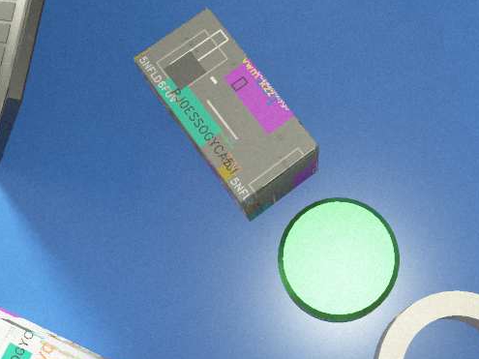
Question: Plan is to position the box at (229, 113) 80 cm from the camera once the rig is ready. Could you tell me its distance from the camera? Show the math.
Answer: True size ≈ 6.7 cm
Edges: (189, 141), (268, 82)
Apparent size = √((268 - 189)² + (141 - 82)²) = 99 px
Focal length ≈ 760 px
Depth = focal length × true size / apparent size = 760 × 6.7 / 99 = 51.4 cm
